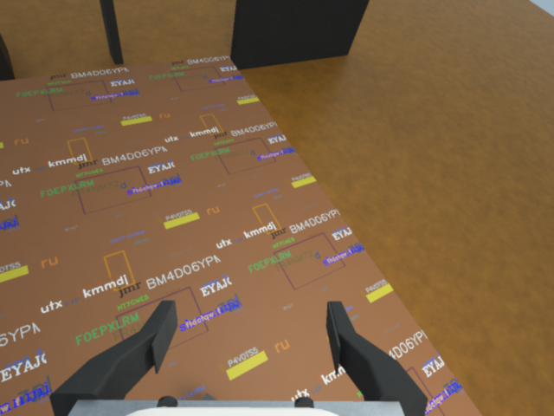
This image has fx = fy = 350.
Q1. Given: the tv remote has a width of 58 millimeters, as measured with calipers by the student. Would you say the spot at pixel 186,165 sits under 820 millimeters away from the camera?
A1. Yes.

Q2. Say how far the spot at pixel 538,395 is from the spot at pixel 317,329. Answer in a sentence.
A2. The distance from the spot at pixel 538,395 to the spot at pixel 317,329 is 1231 millimeters.

